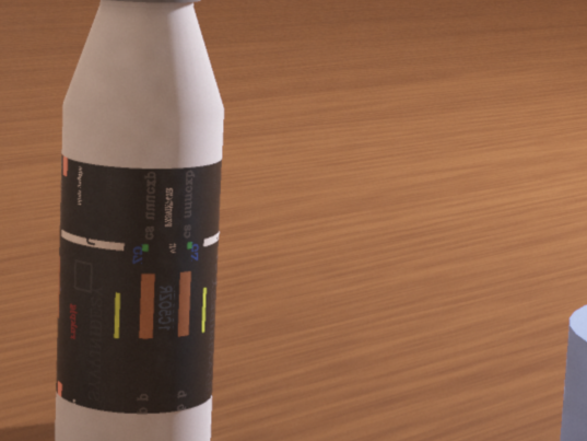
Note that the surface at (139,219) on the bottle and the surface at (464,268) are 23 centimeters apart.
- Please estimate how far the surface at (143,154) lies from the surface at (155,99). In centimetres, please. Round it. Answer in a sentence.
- The Euclidean distance from the surface at (143,154) to the surface at (155,99) measures 1 centimeter.
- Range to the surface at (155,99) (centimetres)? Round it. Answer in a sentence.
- Relative to the camera, the surface at (155,99) sits at a depth of 36 centimeters.
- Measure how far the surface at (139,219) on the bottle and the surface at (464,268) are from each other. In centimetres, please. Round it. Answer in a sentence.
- A string stretched from the surface at (139,219) on the bottle to the surface at (464,268) would measure 23 centimeters.
